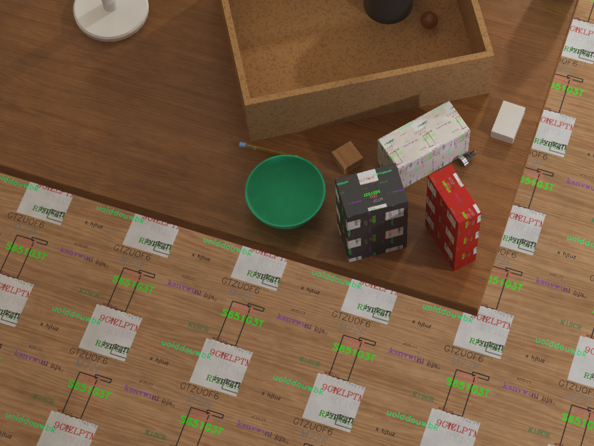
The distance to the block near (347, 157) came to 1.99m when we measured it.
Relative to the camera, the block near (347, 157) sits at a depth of 1.99m.
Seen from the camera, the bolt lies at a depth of 1.99m.
